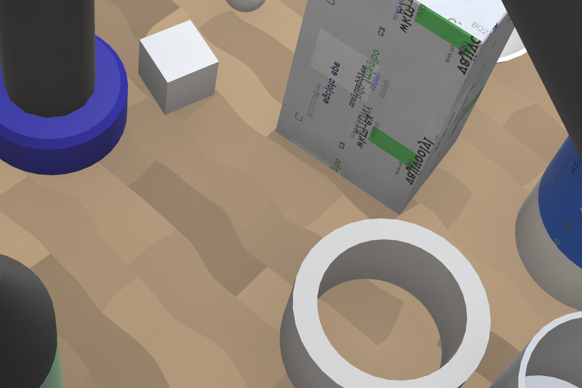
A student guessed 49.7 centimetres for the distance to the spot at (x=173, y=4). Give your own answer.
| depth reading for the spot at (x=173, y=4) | 68 centimetres |
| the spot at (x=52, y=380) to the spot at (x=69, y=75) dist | 17.5 centimetres |
